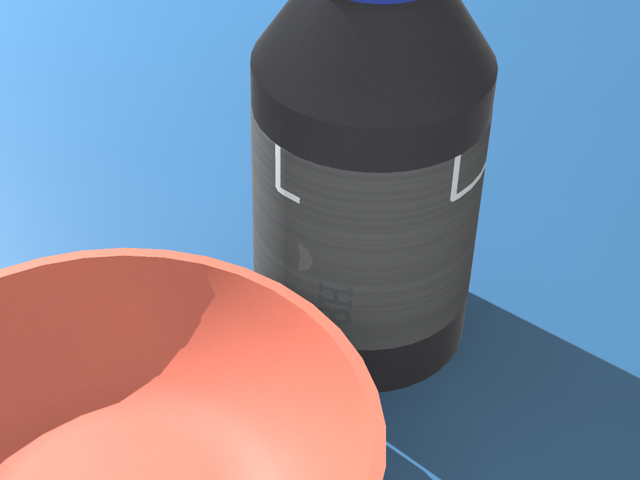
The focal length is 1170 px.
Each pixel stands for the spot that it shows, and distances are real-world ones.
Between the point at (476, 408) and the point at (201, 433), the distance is 7 cm.
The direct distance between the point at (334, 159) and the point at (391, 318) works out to 5 cm.
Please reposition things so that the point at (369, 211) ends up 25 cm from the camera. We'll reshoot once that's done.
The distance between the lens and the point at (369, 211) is 26 cm.
